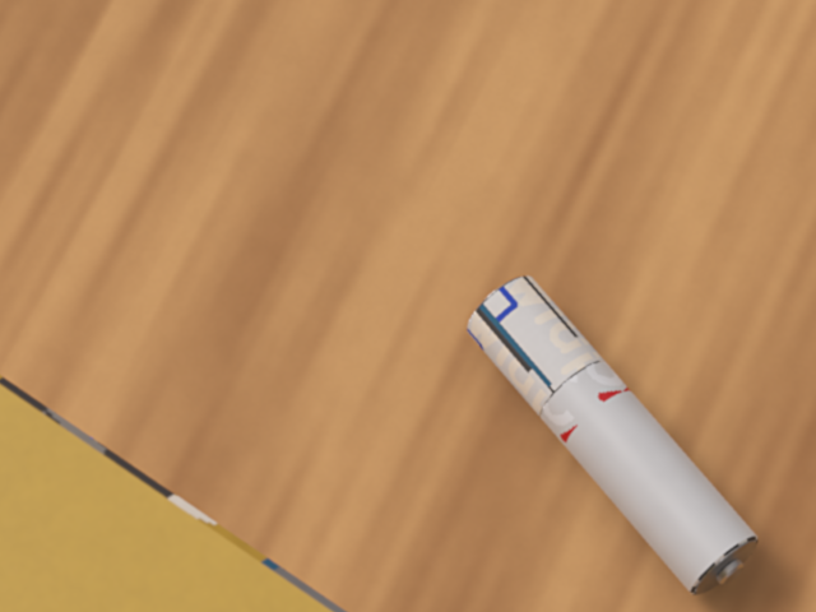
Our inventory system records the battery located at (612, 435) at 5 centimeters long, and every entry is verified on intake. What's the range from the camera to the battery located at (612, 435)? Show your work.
Real span: about 5.0 cm, as given
Endpoints: (491, 293), (734, 577)
Apparent span = sqrt((734 - 491)^2 + (577 - 293)^2) = 374 px
Focal length: about 3420 px
Depth = focal length * real span / apparent span = 3420 * 5.0 / 374 = 45.7 cm
